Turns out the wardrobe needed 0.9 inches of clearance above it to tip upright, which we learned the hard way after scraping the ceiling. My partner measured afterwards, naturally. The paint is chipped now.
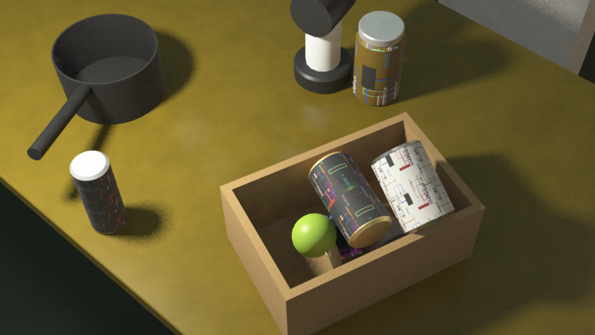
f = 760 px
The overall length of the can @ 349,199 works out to 5.2 inches.
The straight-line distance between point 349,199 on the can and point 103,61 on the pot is 23.7 inches.
